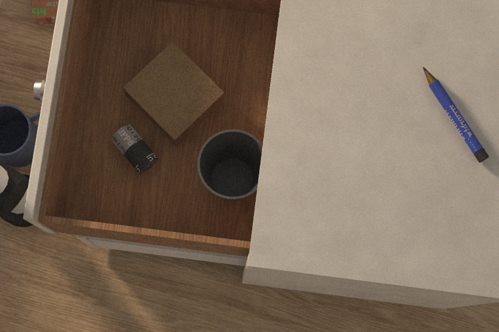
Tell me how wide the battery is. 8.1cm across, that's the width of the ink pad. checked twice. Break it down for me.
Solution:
Distance from the camera ≈ 113.2 cm
Edge pixels: (125, 156), (143, 141)
Size in pixels = √((143 - 125)² + (156 - 141)²) = 23 px
Focal length ≈ 850 px
Actual size = distance from the camera · size in pixels / focal length = 113.2 · 23 / 850 = 3.1 cm
